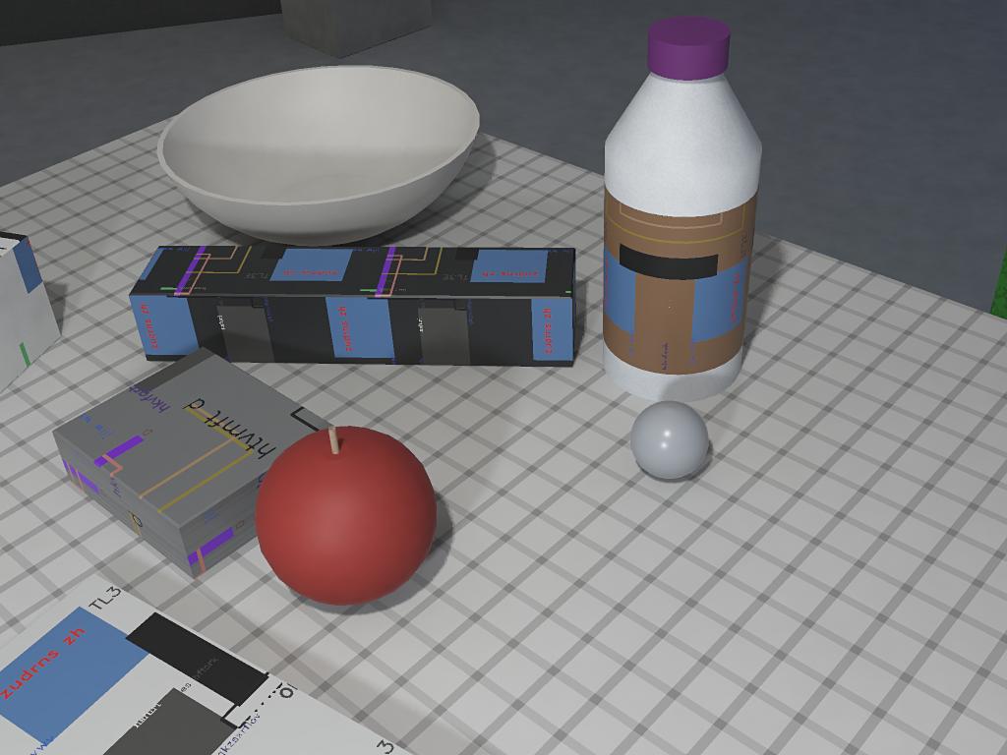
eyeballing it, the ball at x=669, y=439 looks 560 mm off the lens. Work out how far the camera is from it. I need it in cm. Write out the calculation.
Physical size ~ 2.9 cm
Edge pixels: (641, 412), (696, 467)
Size in the image = sqrt((696 - 641)**2 + (467 - 412)**2) = 78 px
Focal length ~ 1160 px
Depth = focal length * physical size / size in the image = 1160 * 2.9 / 78 = 43.1 cm
